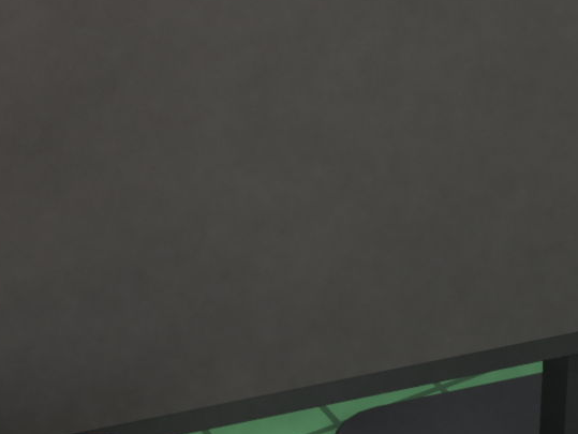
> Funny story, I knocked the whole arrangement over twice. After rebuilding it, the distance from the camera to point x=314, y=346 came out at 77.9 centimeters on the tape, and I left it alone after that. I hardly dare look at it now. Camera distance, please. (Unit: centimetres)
77.9 centimeters
